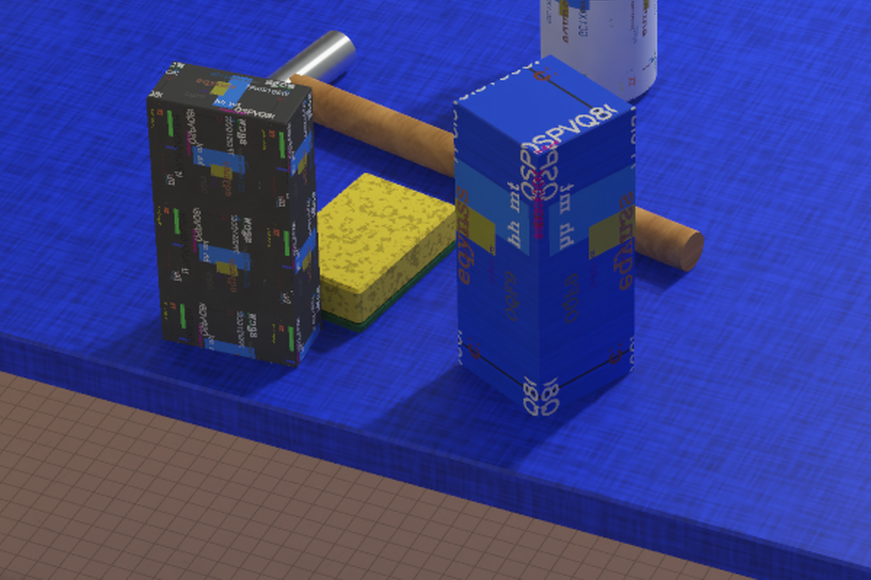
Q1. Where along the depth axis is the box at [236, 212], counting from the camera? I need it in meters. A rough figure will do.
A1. It's about 2.5 m away.

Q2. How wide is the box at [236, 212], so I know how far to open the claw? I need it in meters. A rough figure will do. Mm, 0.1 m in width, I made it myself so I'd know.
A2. It's 0.1 m, as stated.

